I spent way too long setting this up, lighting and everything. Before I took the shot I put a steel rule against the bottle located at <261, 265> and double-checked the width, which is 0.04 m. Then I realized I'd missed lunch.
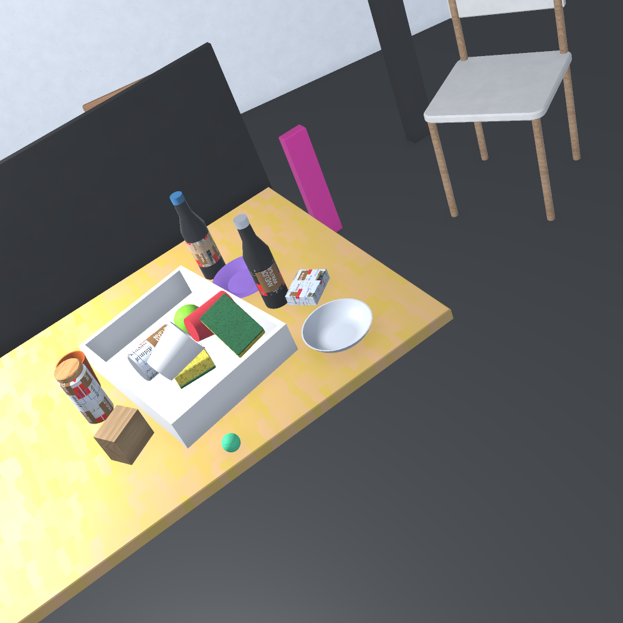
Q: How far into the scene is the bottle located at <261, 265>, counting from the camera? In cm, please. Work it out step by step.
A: Real size ≈ 4.0 cm (as stated)
Endpoints: (247, 266), (271, 255)
Apparent size = √((271 - 247)² + (266 - 255)²) = 26 px
Focal length ≈ 790 px
Distance from the camera = focal length · real size / apparent size = 790 · 4.0 / 26 = 121.5 cm
